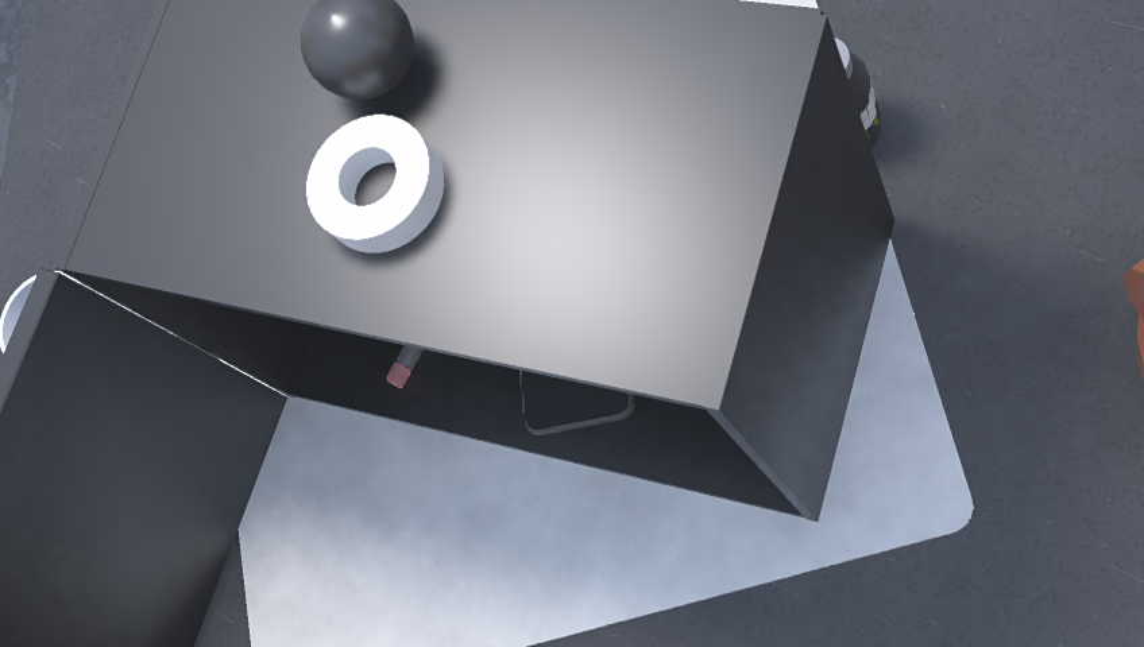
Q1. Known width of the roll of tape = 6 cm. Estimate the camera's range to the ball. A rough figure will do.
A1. approx. 66 cm

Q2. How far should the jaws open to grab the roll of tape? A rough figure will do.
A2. 6 cm

